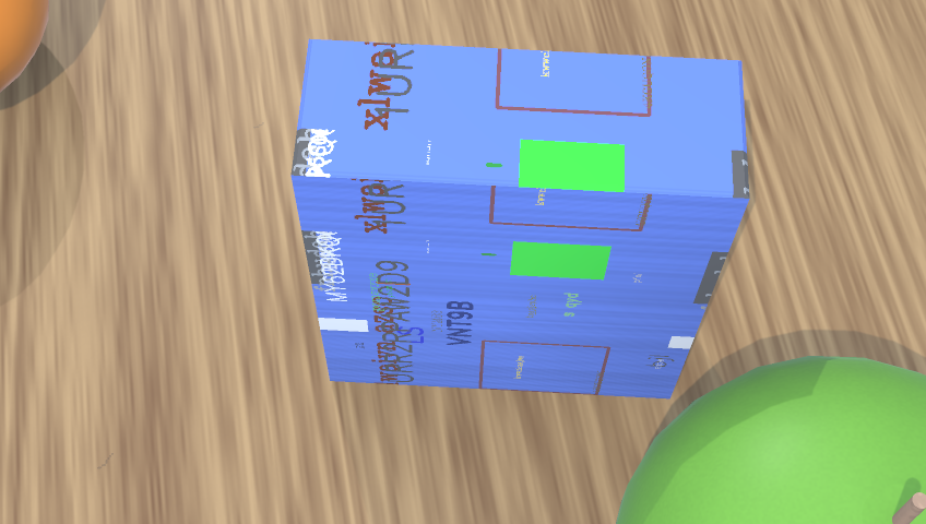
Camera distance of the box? 0.228 meters.
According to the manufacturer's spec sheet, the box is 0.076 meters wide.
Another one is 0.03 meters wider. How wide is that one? 0.106 meters.
